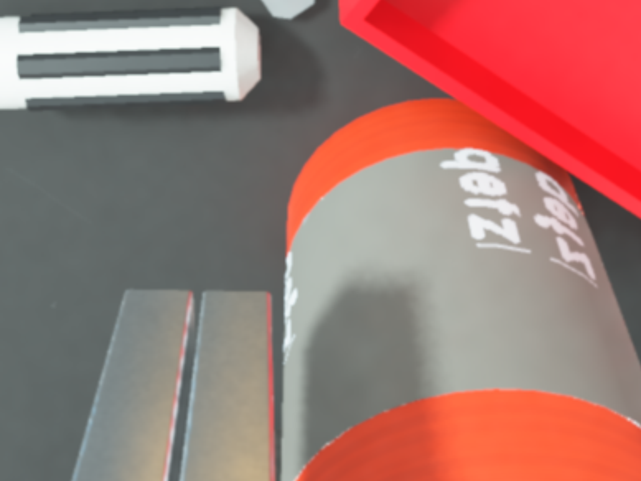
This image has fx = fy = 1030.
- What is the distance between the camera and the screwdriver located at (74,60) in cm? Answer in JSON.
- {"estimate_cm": 14.6}
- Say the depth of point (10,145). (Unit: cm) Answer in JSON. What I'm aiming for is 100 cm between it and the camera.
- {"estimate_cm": 17.2}
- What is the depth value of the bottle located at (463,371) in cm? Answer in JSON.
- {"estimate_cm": 11.9}
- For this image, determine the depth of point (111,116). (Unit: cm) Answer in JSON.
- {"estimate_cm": 16.8}
